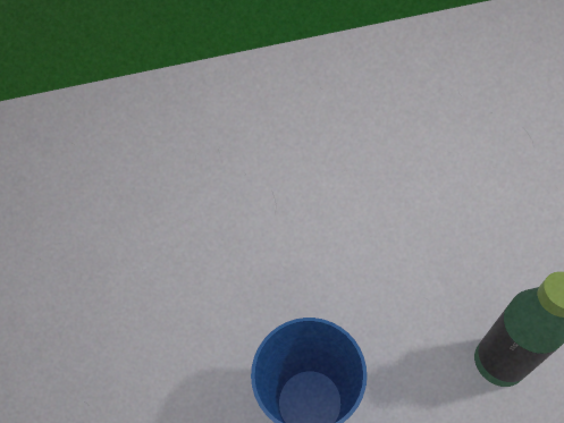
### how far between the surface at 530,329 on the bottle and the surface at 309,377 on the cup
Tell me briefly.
Roughly 202 mm.

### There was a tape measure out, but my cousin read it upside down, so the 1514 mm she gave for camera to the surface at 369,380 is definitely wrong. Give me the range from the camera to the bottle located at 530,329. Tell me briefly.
The bottle located at 530,329 sits about 363 mm away.

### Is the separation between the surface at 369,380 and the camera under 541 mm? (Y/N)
Y

